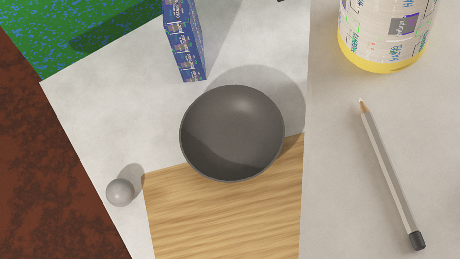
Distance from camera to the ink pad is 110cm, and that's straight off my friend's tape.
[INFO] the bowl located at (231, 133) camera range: 103.4cm
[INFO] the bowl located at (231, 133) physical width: 15.9cm
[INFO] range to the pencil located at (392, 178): 43.6cm
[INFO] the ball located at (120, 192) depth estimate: 97.5cm
